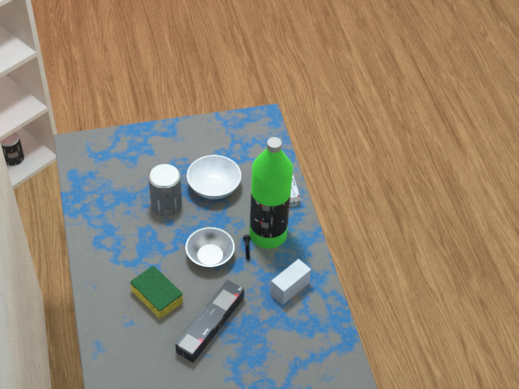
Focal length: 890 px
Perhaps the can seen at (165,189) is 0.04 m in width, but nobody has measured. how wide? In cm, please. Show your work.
Depth ≈ 205.9 cm
Opposite edges: (150, 191), (180, 188)
Span in pixels = √((180 - 150)² + (191 - 188)²) = 30 px
True span = depth × span in pixels / focal length = 205.9 × 30 / 890 = 6.9 cm
